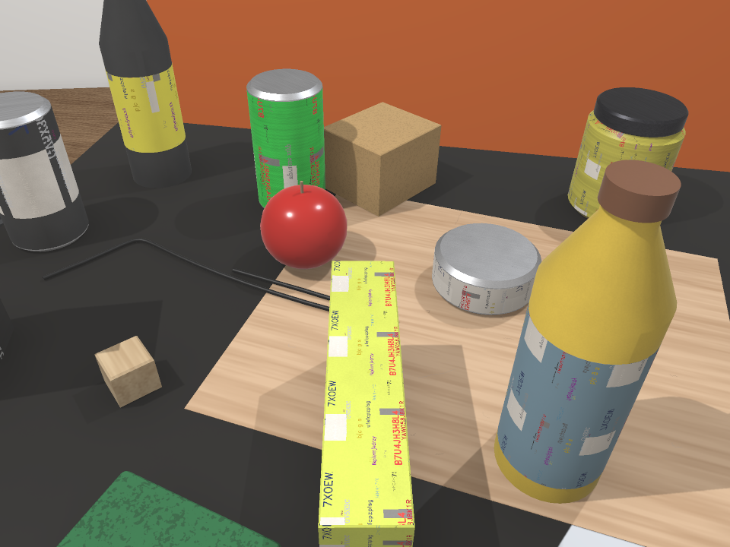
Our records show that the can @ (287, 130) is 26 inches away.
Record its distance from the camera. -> 26 inches
